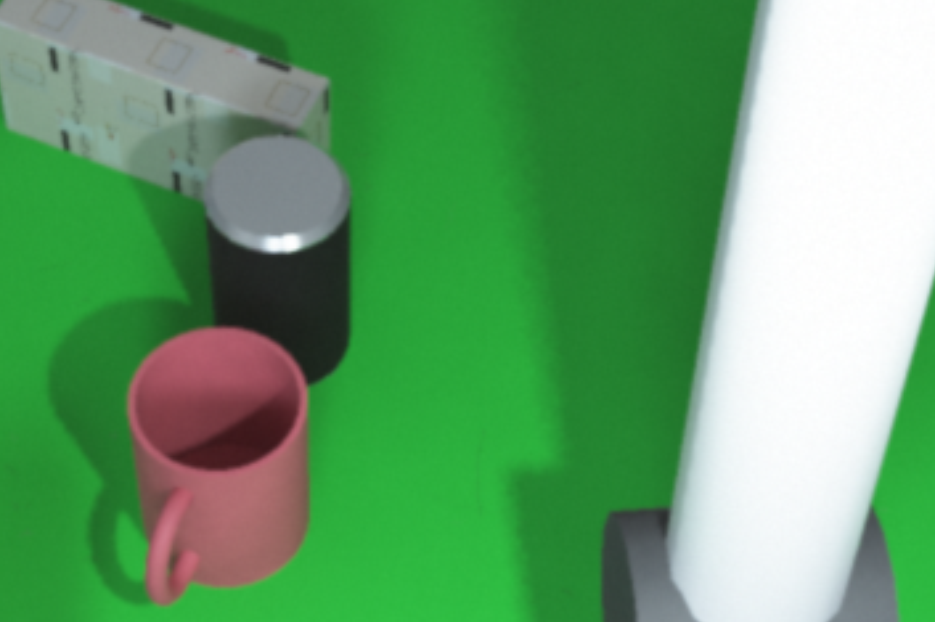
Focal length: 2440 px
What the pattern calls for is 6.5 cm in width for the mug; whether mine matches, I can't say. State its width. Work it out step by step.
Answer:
Distance: about 106.1 cm
Edge pixels: (137, 472), (308, 454)
Span in pixels = sqrt((308 - 137)^2 + (472 - 454)^2) = 172 px
Real span = distance * span in pixels / focal length = 106.1 * 172 / 2440 = 7.5 cm
